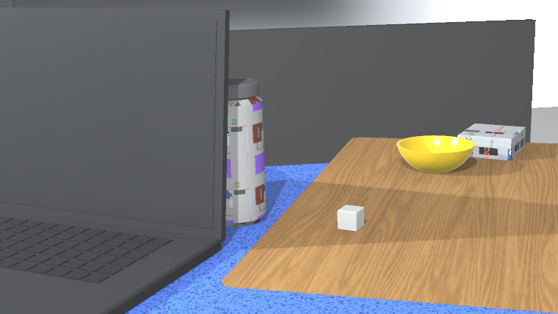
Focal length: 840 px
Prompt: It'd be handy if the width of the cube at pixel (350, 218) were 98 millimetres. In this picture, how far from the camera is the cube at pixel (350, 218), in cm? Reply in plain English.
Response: The cube at pixel (350, 218) has a depth from the camera of 83cm.

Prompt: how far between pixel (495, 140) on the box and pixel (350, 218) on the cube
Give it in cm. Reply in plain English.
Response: As the crow flies, pixel (495, 140) on the box to pixel (350, 218) on the cube is 33.6cm.

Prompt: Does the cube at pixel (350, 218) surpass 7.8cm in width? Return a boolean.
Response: False

